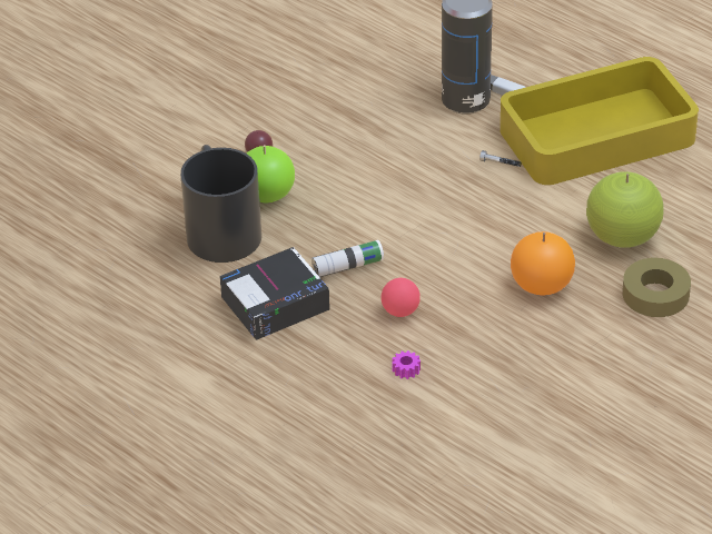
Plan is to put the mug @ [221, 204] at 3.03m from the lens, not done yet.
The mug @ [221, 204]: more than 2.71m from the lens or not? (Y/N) N
